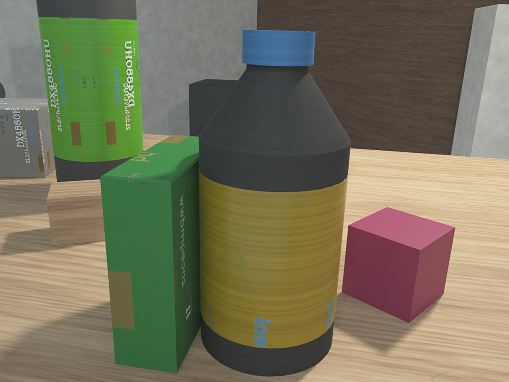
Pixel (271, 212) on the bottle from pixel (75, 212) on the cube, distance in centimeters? about 19.1 cm
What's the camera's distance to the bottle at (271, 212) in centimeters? about 18.5 cm
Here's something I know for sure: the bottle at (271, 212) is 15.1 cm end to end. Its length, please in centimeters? 15.1 cm
